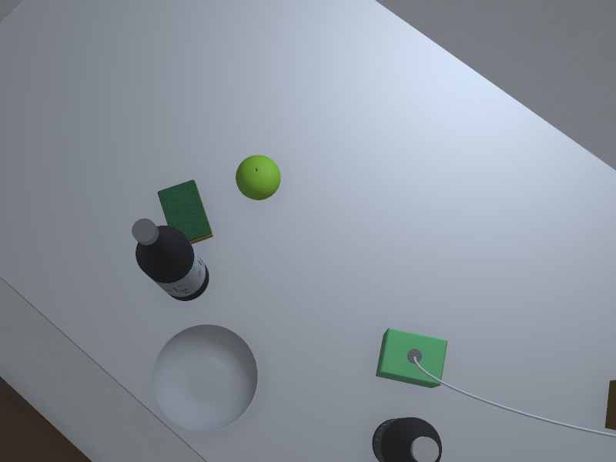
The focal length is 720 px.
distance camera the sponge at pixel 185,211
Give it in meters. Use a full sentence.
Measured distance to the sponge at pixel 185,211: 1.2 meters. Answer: The distance from the camera to the sponge at pixel 185,211 is 1.2 meters.
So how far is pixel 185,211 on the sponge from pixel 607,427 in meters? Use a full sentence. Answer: Measured point to point, pixel 185,211 on the sponge and pixel 607,427 are 0.76 meters apart.
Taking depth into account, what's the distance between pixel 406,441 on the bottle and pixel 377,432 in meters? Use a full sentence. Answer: A string stretched from pixel 406,441 on the bottle to pixel 377,432 would measure 0.19 meters.
